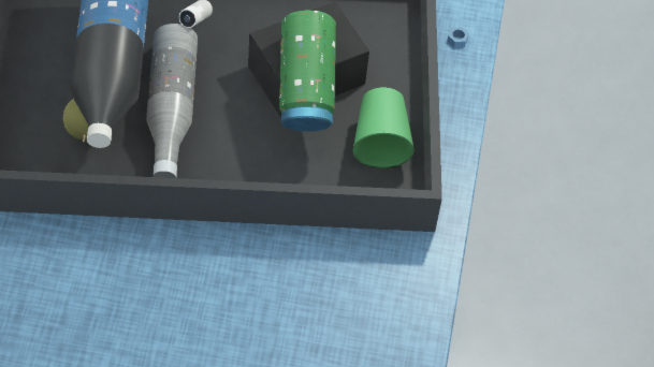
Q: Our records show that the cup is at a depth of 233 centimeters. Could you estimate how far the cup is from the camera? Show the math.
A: Depth ≈ 233.0 cm (given)
There's nothing to calculate: the depth is 233.0 cm.
